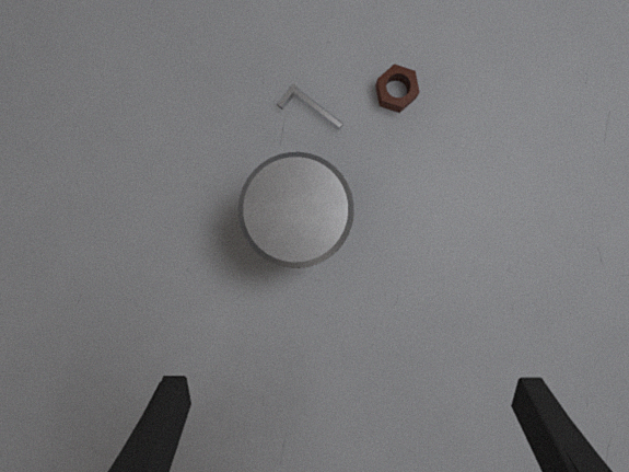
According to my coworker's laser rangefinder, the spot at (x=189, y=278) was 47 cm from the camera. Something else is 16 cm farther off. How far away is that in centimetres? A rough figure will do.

63 cm

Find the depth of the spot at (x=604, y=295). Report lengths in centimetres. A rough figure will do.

46 cm

